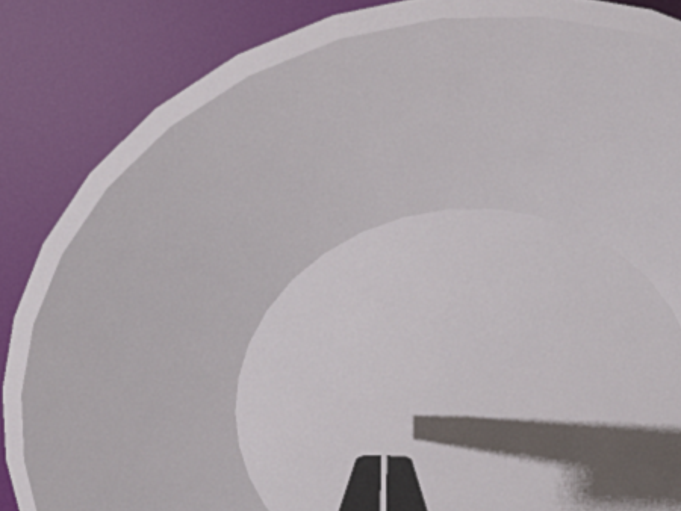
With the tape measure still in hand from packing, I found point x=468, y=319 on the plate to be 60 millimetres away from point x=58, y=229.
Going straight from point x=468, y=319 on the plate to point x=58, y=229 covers 60 millimetres.
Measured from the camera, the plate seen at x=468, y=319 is 111 millimetres away.
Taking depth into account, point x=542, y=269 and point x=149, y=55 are 65 millimetres apart.
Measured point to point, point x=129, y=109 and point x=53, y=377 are 40 millimetres apart.
